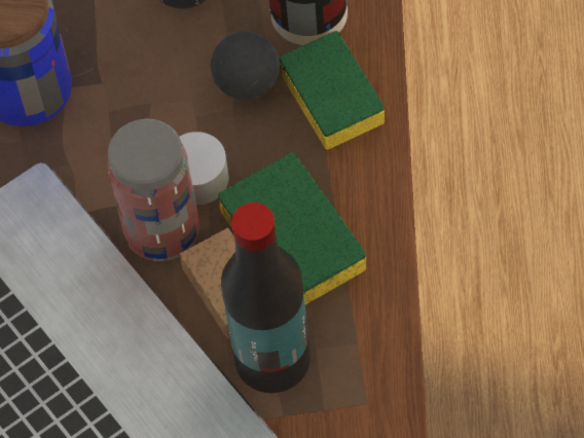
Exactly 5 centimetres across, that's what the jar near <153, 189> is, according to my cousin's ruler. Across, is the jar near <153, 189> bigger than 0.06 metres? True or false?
False
